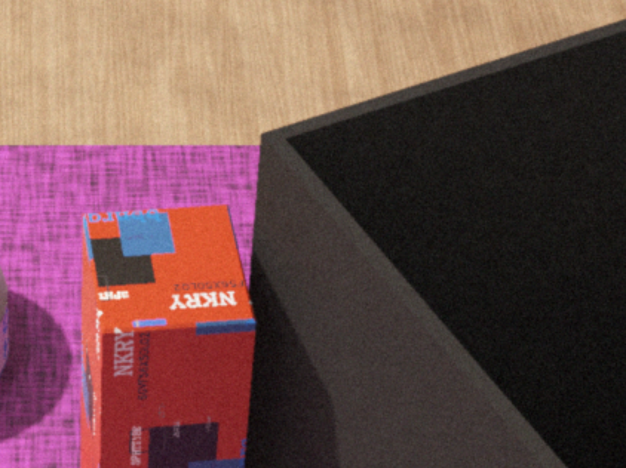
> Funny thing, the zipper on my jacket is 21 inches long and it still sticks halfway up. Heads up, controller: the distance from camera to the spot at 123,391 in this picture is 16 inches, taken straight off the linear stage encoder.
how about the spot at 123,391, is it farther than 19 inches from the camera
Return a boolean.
False
